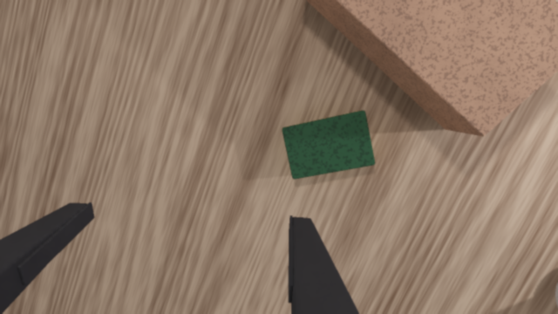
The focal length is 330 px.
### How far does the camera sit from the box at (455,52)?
24 centimeters

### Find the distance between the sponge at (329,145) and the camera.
33.8 centimeters

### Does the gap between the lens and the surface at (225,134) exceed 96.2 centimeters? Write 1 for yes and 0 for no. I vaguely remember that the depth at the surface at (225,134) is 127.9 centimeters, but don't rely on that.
0

